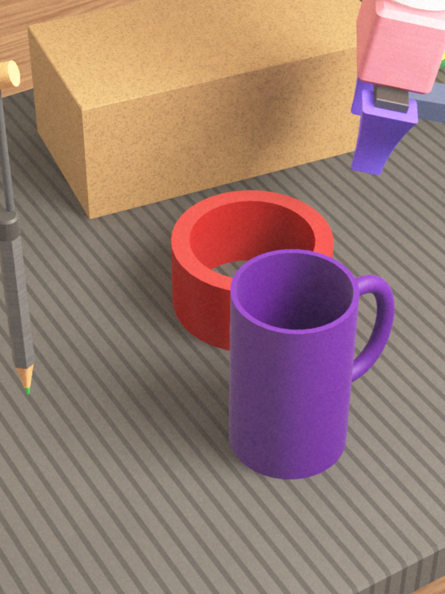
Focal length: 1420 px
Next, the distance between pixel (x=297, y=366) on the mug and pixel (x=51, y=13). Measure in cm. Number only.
201.8
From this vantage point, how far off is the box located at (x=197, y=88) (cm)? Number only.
91.5
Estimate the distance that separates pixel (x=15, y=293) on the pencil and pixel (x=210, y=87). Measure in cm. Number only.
34.1
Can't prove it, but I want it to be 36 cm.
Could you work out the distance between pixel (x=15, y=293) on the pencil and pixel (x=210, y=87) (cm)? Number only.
34.1
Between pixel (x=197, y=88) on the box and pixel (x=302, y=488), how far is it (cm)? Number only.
28.5
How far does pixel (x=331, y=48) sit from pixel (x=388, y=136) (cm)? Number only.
14.5
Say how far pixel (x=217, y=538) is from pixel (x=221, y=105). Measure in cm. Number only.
31.4
